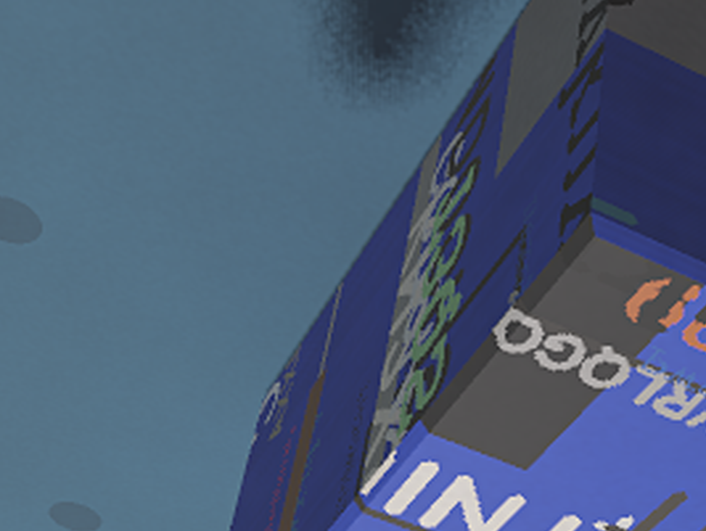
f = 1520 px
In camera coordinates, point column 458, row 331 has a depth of 0.1 m.
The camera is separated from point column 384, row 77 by 0.127 m.
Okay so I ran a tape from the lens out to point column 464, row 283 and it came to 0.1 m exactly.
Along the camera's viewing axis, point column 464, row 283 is 0.1 m out.
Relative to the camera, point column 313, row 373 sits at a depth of 0.136 m.
